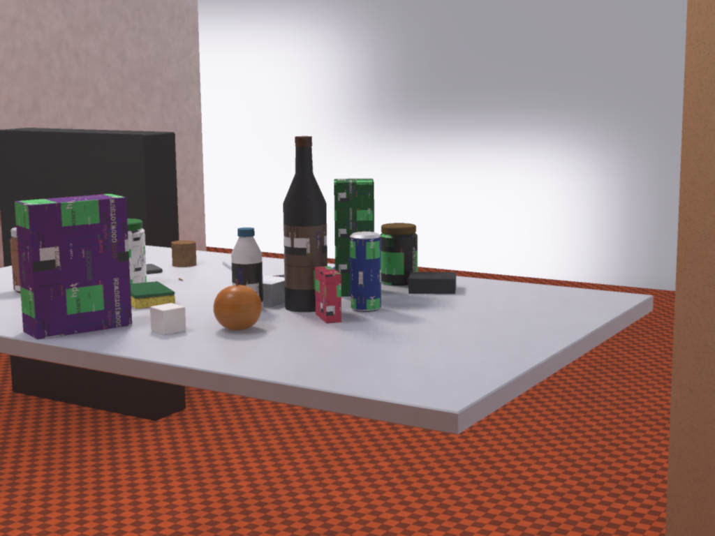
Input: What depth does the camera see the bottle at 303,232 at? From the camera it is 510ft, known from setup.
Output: It looks closer to 6.3ft, so I'd double-check that 510ft.
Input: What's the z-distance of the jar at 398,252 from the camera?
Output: 7.1ft.
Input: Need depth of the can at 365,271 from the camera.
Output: 6.3ft.
